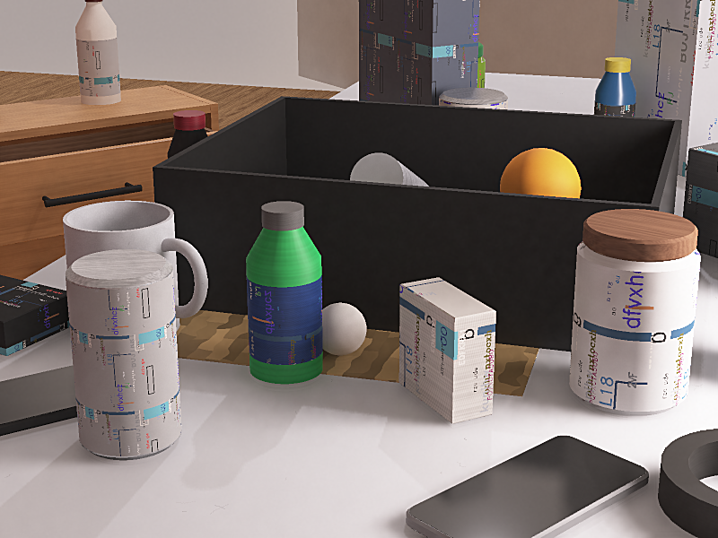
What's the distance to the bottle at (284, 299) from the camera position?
34.2 inches
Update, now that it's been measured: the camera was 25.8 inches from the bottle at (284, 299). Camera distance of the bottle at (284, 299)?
25.8 inches
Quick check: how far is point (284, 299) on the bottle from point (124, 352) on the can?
4.4 inches
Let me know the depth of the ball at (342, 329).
27.2 inches
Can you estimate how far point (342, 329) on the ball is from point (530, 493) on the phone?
7 inches
